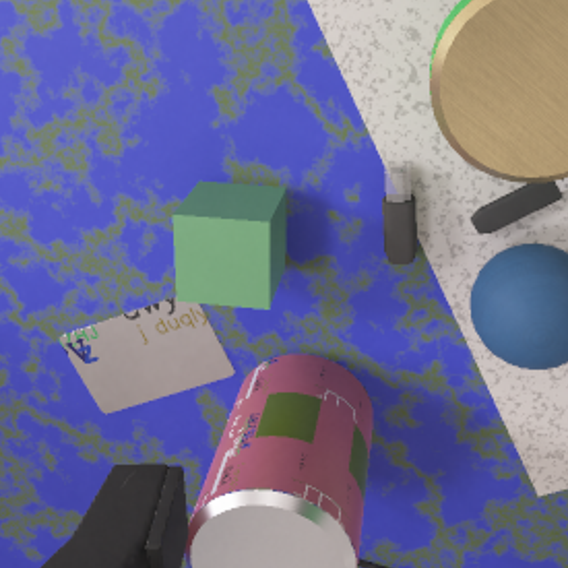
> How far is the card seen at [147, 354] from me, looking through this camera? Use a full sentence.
The distance from the camera to the card seen at [147, 354] is 43.5 centimetres.
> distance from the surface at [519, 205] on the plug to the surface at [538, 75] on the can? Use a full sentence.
The direct distance between the surface at [519, 205] on the plug and the surface at [538, 75] on the can works out to 7.3 centimetres.
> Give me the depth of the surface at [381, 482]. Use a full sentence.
The distance from the camera to the surface at [381, 482] is 44.9 centimetres.
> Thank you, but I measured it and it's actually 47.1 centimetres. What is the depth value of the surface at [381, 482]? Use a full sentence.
The distance between the lens and the surface at [381, 482] is 47.1 centimetres.
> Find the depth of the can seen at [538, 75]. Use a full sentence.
Relative to the camera, the can seen at [538, 75] sits at a depth of 31.2 centimetres.
